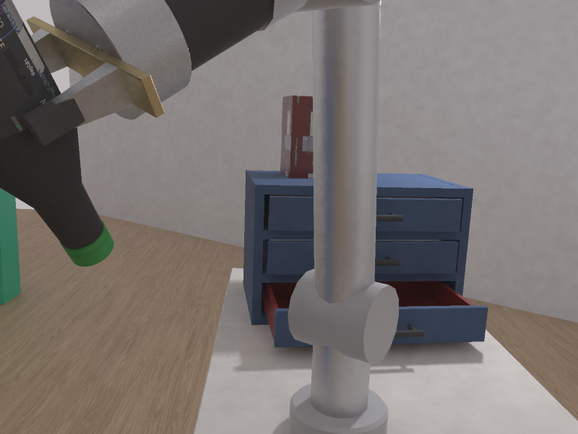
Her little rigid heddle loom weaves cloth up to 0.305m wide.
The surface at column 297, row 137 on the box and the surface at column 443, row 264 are 0.366m apart.
